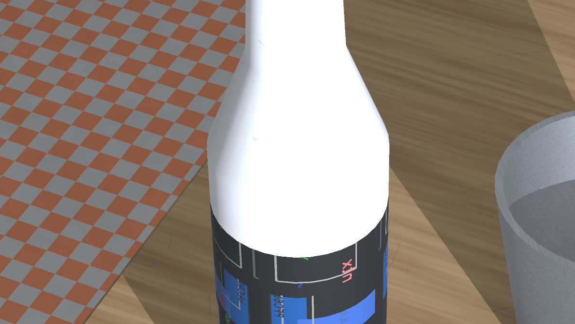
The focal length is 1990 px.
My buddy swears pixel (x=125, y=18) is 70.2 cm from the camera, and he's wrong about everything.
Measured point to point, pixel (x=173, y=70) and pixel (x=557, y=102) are 146.2 cm apart.
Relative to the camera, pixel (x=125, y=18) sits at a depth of 238.8 cm.
